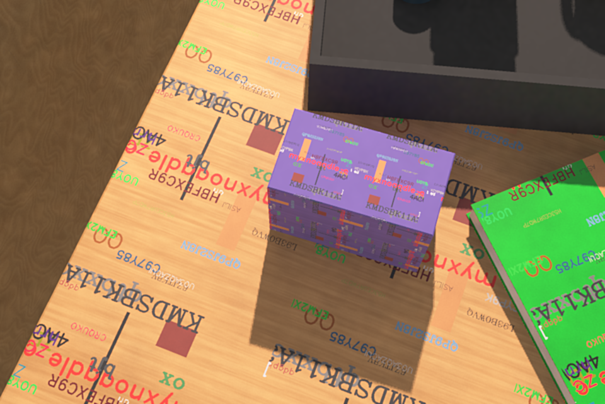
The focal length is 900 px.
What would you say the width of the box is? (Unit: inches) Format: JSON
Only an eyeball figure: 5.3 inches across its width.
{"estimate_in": 4.5}
